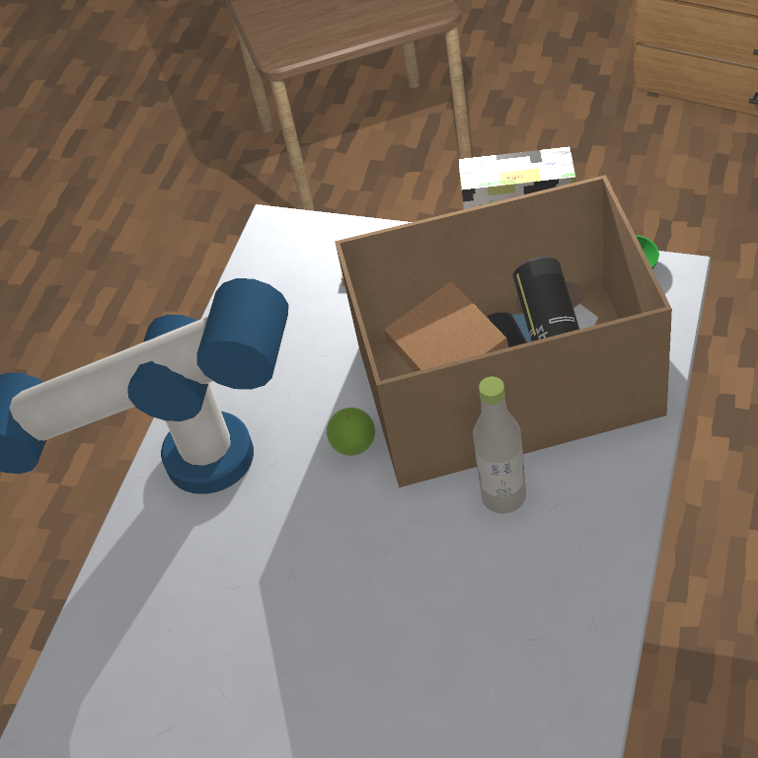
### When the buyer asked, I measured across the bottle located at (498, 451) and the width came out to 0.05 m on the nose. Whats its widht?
0.05 m.

